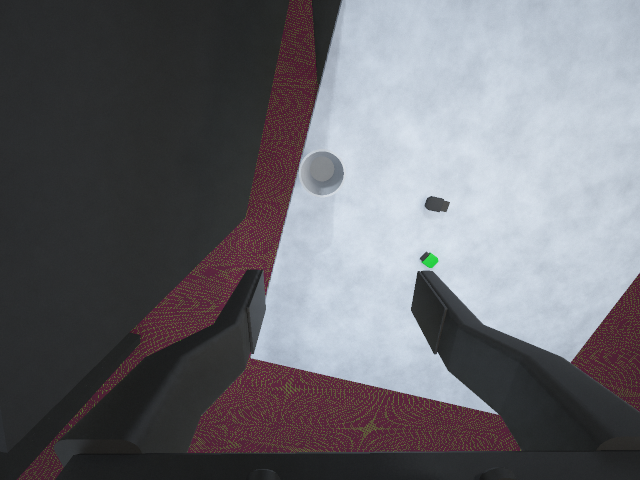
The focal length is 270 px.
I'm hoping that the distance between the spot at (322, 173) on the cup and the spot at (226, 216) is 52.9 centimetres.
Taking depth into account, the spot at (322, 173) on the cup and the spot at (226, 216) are 73.7 centimetres apart.
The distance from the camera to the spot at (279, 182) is 140 centimetres.
